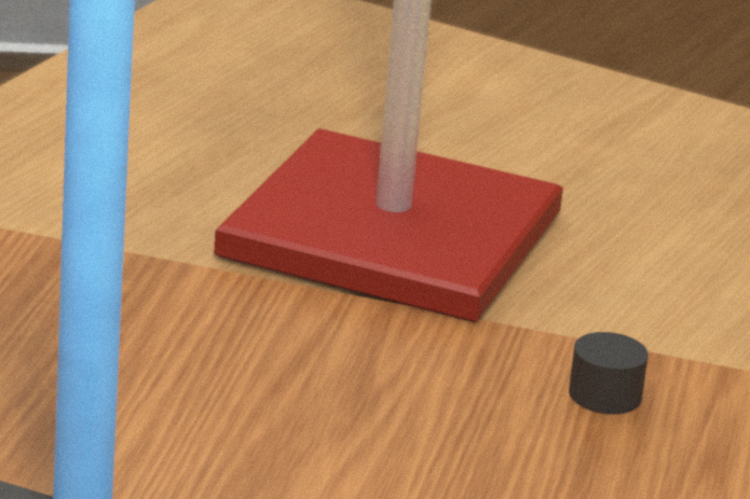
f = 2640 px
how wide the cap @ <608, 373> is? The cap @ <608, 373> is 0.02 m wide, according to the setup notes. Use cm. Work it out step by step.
Actual size = 2.0 cm (as stated)
So the width is 2.0 cm.
